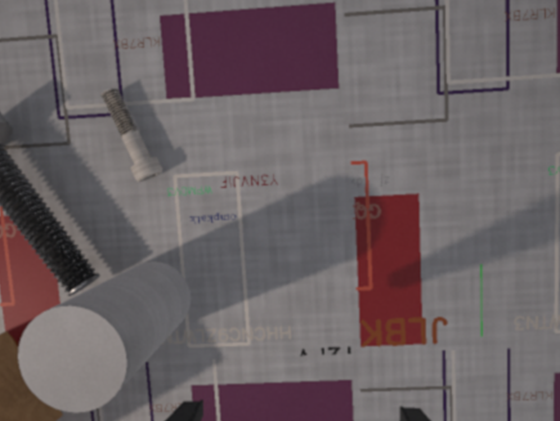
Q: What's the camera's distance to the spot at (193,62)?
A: 20.3 cm
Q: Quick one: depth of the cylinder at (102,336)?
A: 13.8 cm
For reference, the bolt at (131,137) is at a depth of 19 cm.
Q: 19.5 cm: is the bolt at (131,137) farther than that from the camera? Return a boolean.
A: false
